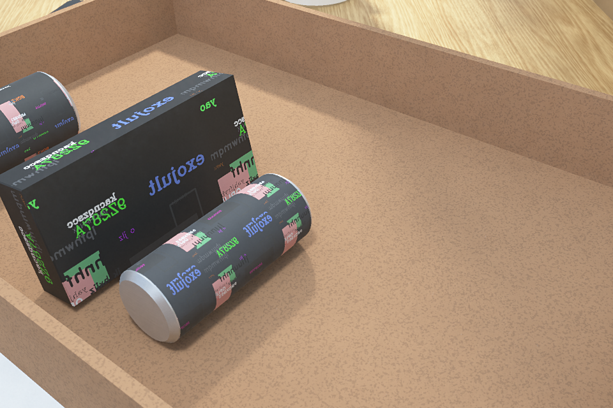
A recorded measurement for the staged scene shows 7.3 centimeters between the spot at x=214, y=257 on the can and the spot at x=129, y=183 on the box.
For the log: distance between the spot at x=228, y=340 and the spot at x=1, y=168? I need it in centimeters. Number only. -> 21.4
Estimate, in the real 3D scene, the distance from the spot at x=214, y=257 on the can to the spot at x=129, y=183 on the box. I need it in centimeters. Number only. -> 7.3
